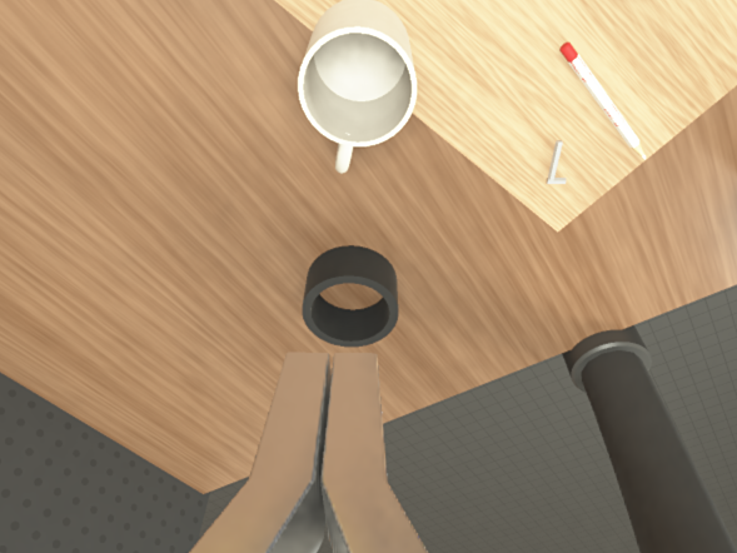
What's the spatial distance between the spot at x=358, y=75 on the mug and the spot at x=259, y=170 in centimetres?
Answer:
12.3
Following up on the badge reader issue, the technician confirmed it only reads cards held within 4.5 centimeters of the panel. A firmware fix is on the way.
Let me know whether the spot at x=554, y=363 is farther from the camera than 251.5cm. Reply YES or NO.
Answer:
NO.
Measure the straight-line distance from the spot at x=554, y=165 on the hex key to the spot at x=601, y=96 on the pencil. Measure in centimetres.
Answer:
6.5
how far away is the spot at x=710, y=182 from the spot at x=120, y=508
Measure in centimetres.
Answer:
77.2
